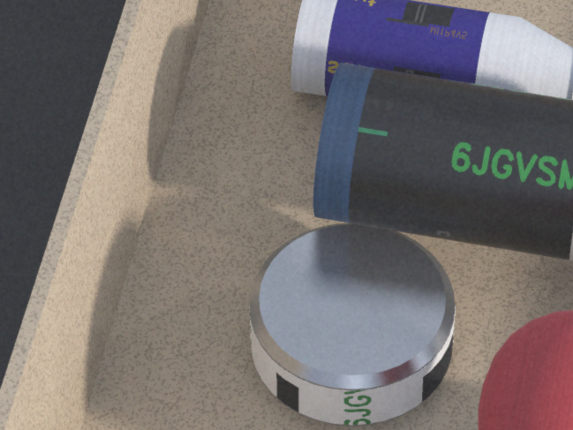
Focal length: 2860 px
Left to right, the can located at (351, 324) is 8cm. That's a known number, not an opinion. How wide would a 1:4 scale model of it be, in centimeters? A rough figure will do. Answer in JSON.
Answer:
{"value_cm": 2}
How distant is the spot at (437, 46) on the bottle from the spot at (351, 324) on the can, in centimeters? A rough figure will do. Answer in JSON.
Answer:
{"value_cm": 14}
